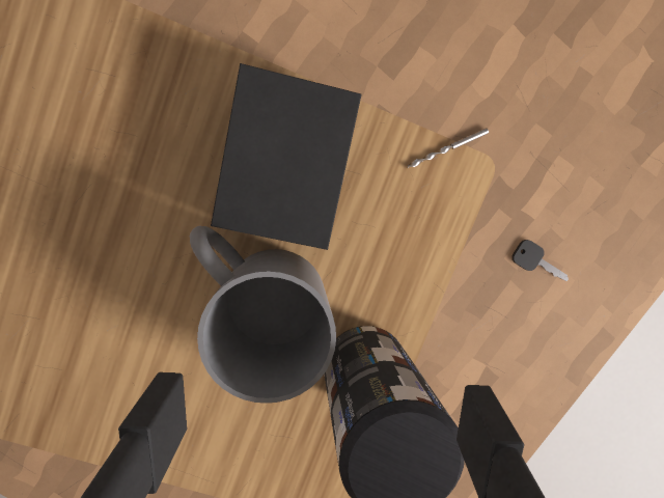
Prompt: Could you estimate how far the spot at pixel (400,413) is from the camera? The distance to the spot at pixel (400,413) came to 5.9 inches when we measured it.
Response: 5.9 inches

